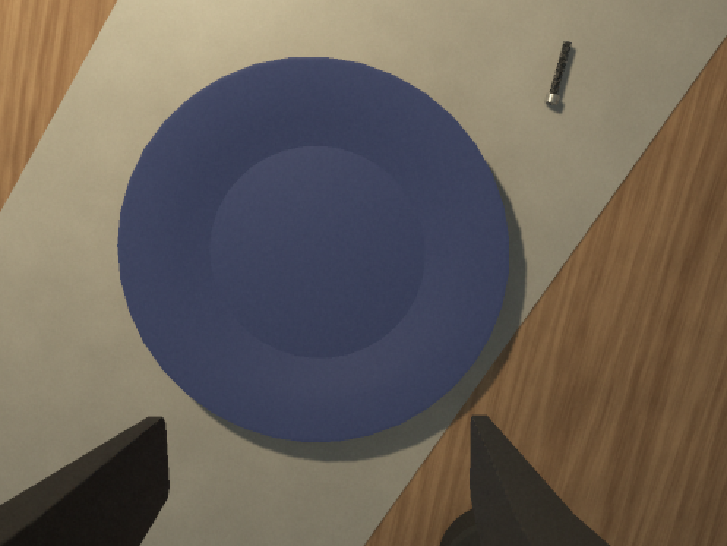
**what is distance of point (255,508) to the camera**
44.3cm.

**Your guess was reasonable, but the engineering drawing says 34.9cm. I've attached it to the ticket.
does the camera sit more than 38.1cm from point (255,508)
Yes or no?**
No.

